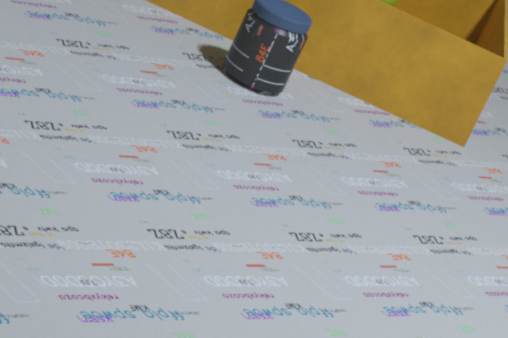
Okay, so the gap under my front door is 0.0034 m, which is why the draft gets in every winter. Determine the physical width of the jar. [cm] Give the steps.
Depth ≈ 255.3 cm
Endpoints: (238, 31), (297, 59)
Size in pixels = √((297 − 238)² + (59 − 31)²) = 65 px
Focal length ≈ 2260 px
Real size = depth × size in pixels ÷ focal length = 255.3 × 65 ÷ 2260 = 7.3 cm
